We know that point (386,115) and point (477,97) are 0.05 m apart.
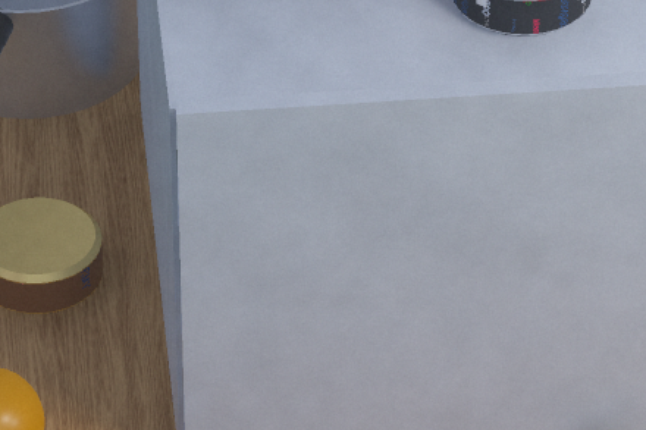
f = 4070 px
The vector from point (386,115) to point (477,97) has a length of 0.05 m.
